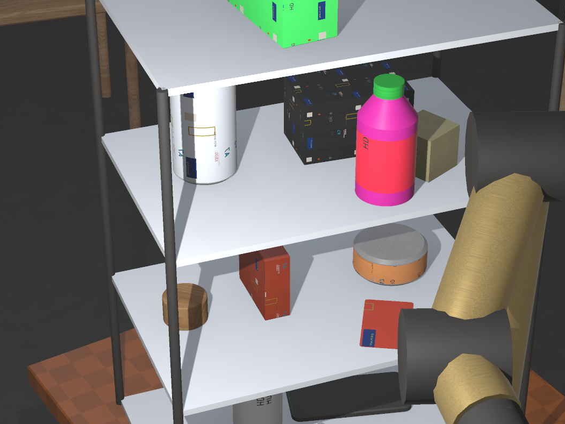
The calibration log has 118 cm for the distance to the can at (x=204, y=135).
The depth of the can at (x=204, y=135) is 118 cm.
